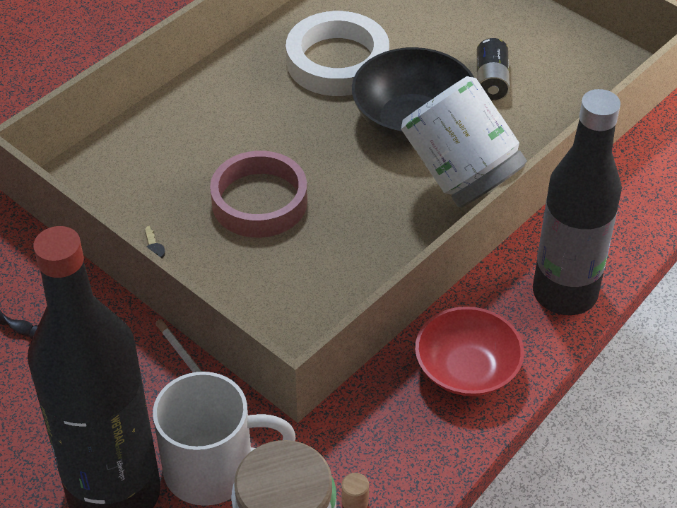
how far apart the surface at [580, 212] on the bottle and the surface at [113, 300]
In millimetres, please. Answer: 425 mm
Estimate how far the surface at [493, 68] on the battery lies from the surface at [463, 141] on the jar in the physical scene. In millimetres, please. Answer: 197 mm
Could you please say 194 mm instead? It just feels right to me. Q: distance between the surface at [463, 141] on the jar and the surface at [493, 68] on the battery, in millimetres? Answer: 197 mm
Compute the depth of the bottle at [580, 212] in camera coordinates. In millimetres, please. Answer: 1148 mm
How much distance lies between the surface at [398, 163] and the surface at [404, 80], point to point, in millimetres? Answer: 108 mm
